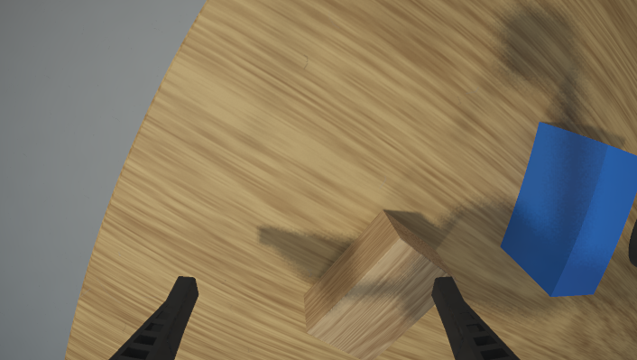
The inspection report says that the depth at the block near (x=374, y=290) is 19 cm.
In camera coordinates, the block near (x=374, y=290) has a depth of 19 cm.
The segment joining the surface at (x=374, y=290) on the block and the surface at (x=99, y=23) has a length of 96 cm.
